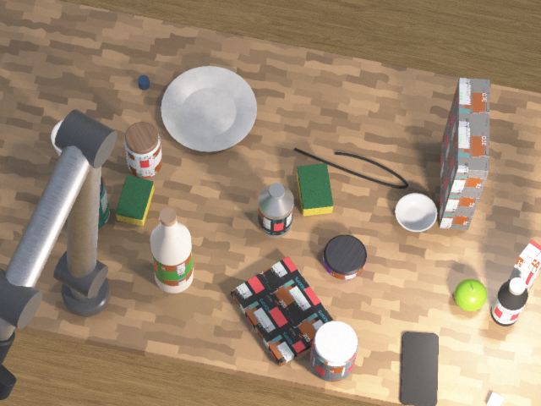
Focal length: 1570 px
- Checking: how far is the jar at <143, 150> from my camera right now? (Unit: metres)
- Approximately 3.06 m.
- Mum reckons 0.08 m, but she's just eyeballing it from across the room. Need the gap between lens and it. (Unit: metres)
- Approximately 3.06 m.
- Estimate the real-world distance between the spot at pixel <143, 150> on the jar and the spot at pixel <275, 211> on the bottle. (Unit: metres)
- Approximately 0.29 m.
